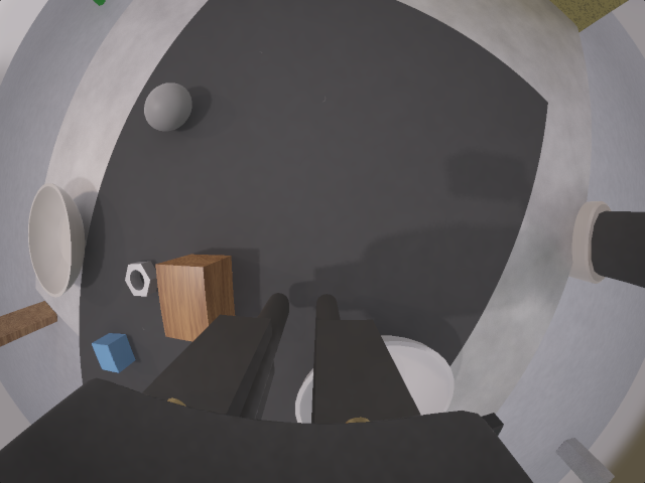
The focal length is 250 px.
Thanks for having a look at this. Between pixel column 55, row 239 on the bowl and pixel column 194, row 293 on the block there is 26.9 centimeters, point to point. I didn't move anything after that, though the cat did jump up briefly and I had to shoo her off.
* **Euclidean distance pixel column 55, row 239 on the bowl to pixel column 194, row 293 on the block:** 26.9 centimeters
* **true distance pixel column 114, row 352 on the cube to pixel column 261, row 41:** 35.1 centimeters
